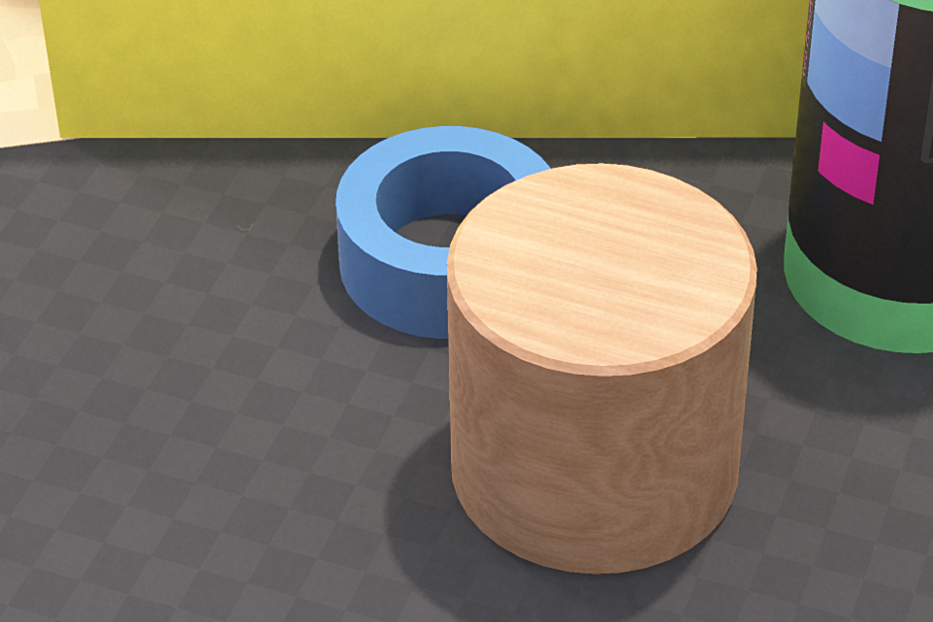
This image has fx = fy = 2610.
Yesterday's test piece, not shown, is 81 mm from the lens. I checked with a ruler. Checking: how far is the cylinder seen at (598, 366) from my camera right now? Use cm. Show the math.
Real span ≈ 5.8 cm
Opposite edges: (449, 369), (748, 369)
Span in the image = 748 - 449 = 299 px
Distance from the camera = focal length · real span / span in the image = 2610 · 5.8 / 299 = 50.6 cm
